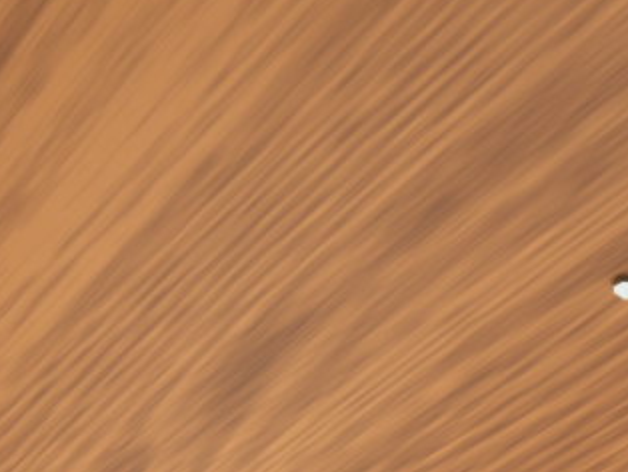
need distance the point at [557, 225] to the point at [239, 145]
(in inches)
Roughly 3.8 inches

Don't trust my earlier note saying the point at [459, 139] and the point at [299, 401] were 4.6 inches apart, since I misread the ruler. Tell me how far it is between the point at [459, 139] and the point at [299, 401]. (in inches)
Roughly 4.7 inches

